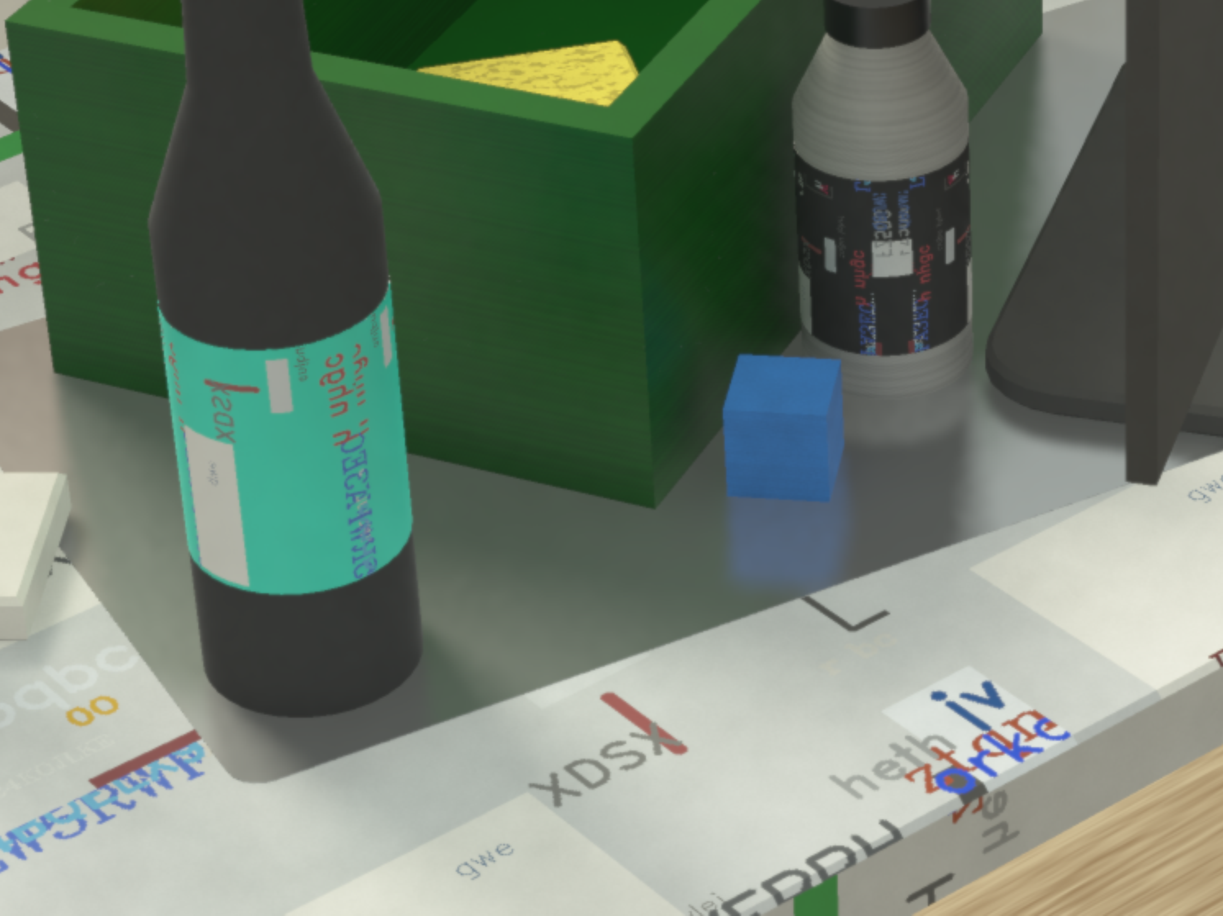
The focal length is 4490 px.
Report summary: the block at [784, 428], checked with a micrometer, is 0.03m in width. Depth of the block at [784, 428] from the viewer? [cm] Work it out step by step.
Real size = 3.0 cm, as given
Endpoints: (724, 425), (844, 431)
Size in pixels = √((844 - 724)² + (431 - 425)²) = 120 px
Distance = focal length · real size / size in pixels = 4490 · 3.0 / 120 = 112.2 cm
